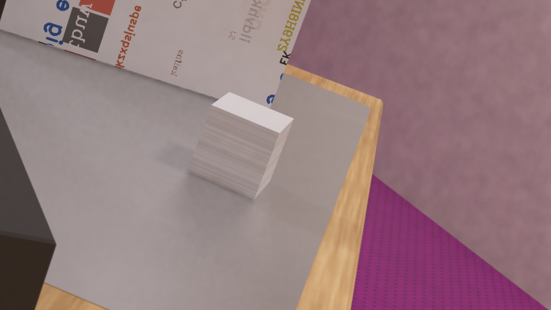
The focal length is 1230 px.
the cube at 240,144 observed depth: 48 centimeters
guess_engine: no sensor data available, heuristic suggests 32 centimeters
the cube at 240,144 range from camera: 48 centimeters
